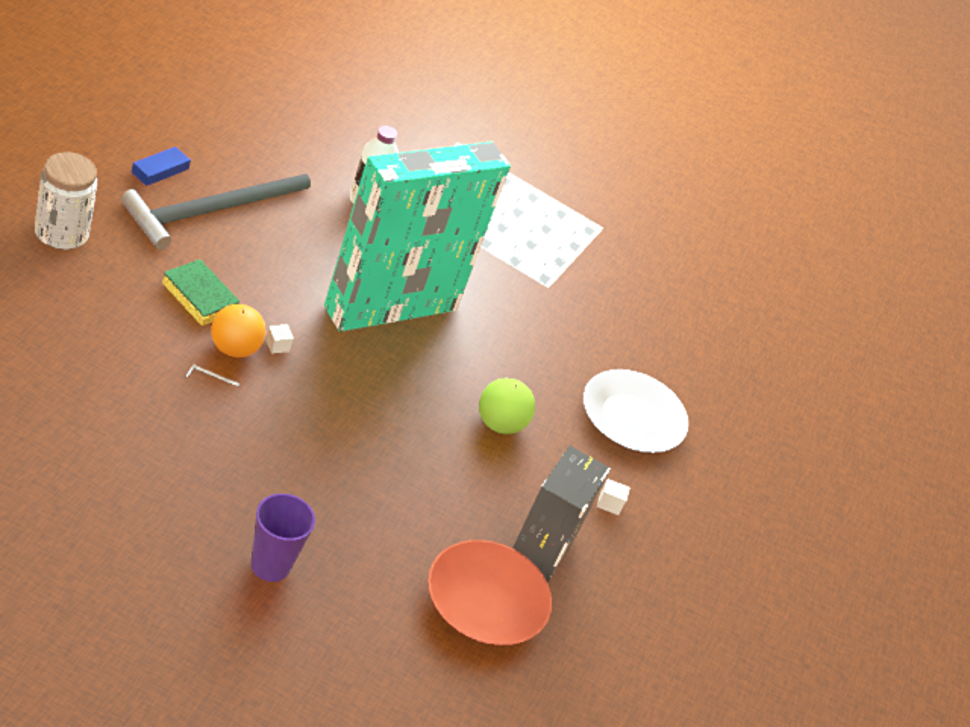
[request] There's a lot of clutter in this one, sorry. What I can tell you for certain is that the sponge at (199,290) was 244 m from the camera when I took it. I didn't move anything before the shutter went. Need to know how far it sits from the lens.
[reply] About 244 cm, going by the photo. Is 244 m a typo?
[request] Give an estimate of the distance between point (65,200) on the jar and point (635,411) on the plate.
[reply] 90 cm
